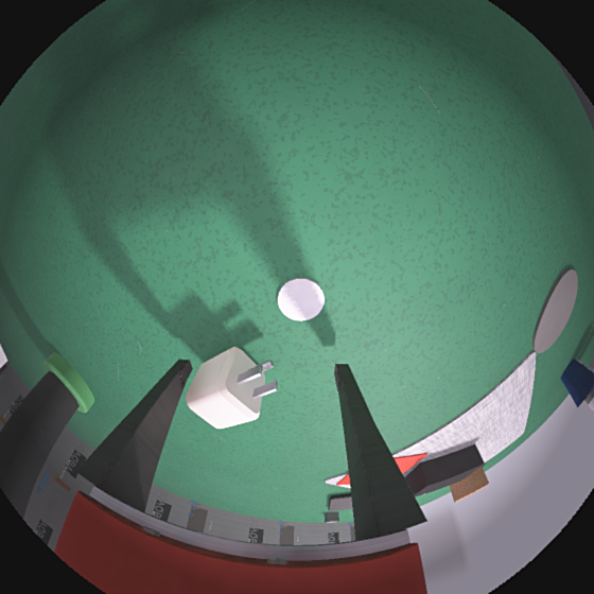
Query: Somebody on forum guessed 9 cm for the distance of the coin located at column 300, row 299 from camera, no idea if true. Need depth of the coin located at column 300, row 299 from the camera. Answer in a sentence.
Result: That's 10.9 cm.
